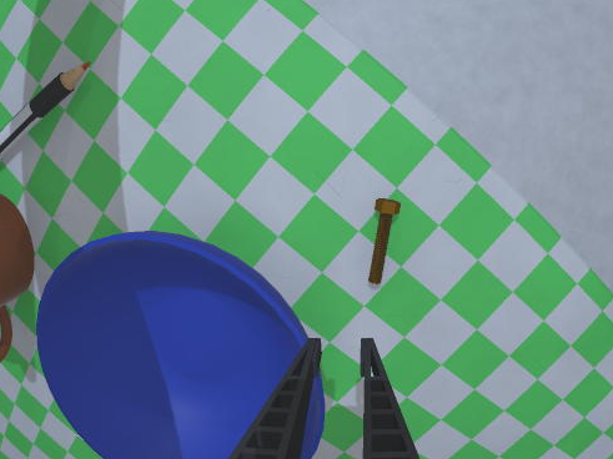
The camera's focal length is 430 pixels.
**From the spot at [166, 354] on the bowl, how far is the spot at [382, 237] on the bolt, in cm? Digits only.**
16.9

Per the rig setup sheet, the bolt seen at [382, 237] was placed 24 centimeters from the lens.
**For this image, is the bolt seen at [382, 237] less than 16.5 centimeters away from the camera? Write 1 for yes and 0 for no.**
0

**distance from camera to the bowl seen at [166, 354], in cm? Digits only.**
28.1

